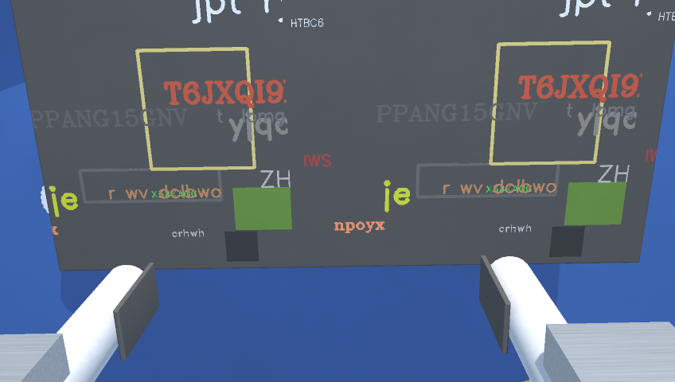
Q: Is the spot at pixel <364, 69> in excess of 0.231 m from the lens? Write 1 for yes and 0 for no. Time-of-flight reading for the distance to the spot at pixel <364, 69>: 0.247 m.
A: 1.
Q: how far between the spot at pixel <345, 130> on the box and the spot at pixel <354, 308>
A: Taking depth into account, the spot at pixel <345, 130> on the box and the spot at pixel <354, 308> are 0.179 m apart.
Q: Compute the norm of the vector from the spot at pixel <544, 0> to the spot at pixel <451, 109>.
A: A string stretched from the spot at pixel <544, 0> to the spot at pixel <451, 109> would measure 0.055 m.
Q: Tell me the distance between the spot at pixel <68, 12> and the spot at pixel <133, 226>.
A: A string stretched from the spot at pixel <68, 12> to the spot at pixel <133, 226> would measure 0.092 m.
